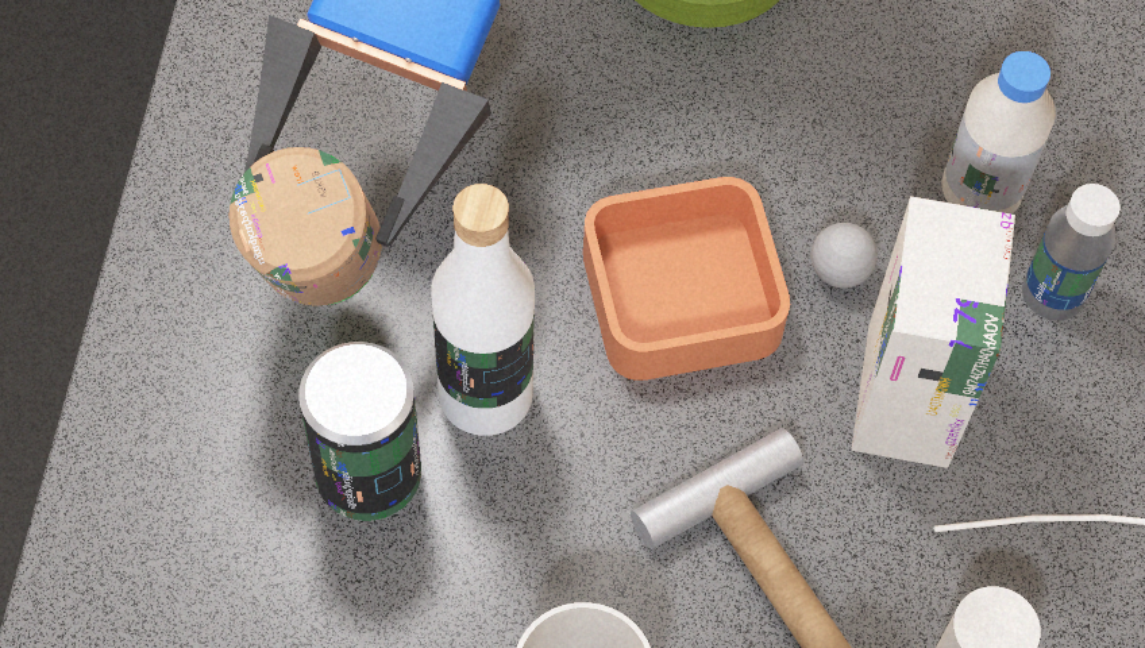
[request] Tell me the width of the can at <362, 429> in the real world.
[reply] 0.2 ft
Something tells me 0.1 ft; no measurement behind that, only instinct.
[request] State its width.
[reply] 0.2 ft
